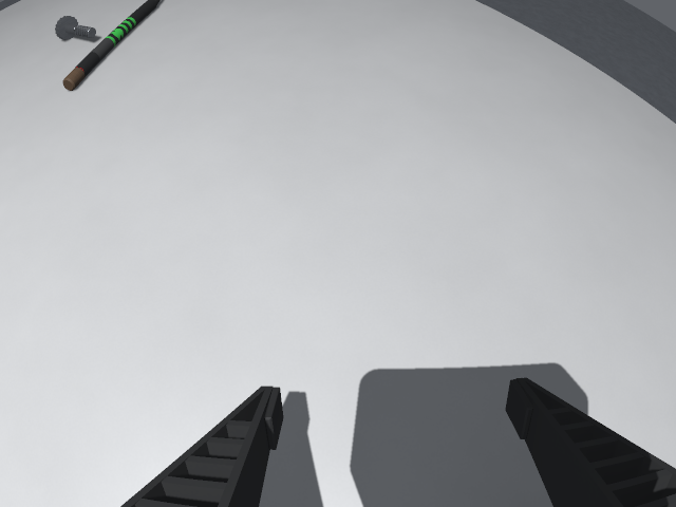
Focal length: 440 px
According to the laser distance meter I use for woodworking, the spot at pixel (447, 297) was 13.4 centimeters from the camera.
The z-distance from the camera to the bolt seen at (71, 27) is 22.5 centimeters.
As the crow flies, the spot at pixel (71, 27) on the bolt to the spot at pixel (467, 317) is 29.2 centimeters.
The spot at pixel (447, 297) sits 13.4 centimeters from the camera.
